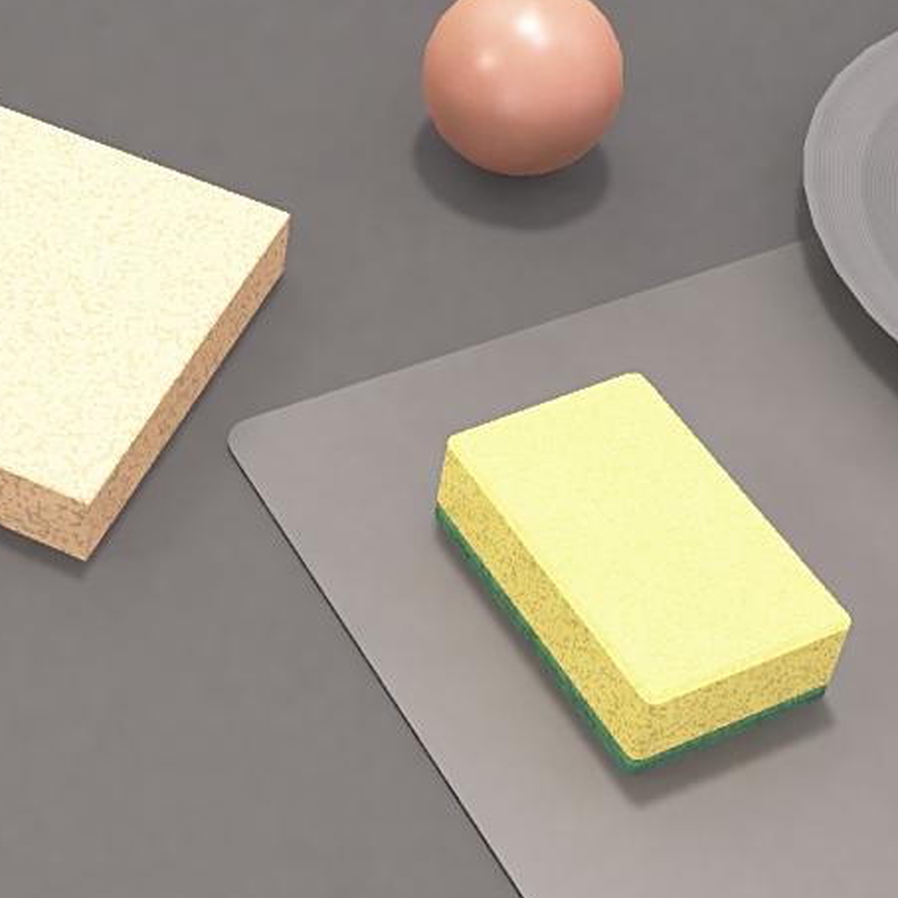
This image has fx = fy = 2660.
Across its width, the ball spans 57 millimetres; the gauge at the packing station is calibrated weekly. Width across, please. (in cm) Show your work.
Real size = 5.7 cm (your figure)
No estimate is needed, so the answer is 5.7 cm.
